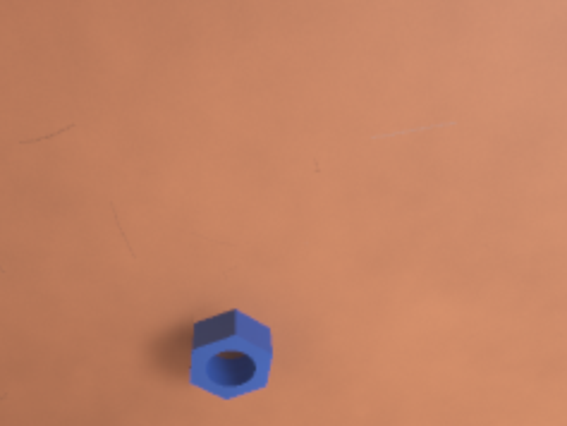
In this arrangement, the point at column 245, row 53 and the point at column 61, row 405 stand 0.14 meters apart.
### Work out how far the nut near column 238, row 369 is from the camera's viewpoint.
0.19 meters

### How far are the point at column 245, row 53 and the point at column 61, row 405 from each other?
0.14 meters

